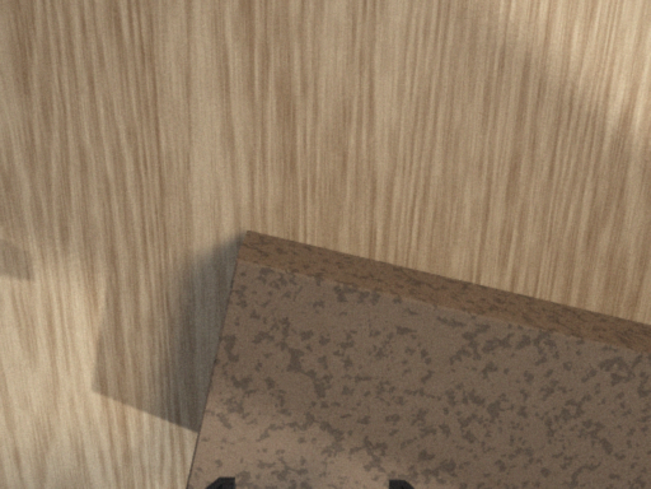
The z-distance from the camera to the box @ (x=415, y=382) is 0.167 meters.
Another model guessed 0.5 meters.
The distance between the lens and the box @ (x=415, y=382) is 0.167 meters.
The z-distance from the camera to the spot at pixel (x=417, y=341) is 0.162 meters.
